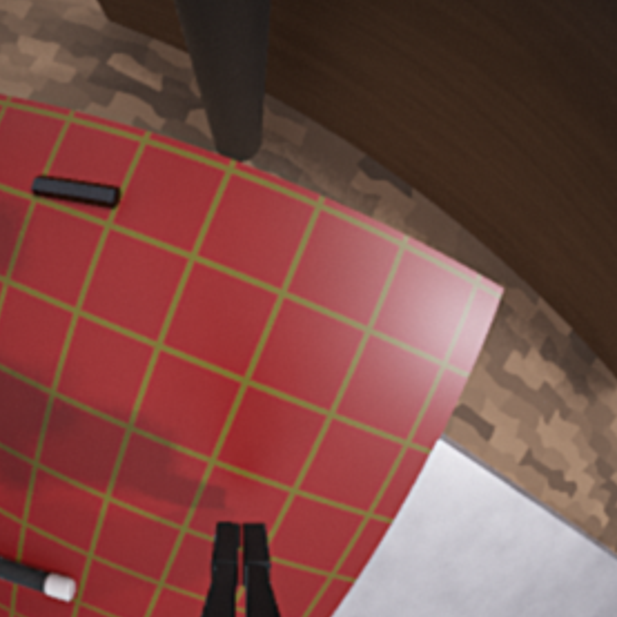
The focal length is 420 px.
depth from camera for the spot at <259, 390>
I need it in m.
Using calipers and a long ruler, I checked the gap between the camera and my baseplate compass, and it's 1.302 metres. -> About 0.156 metres
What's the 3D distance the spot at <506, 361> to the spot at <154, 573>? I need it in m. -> About 0.863 metres
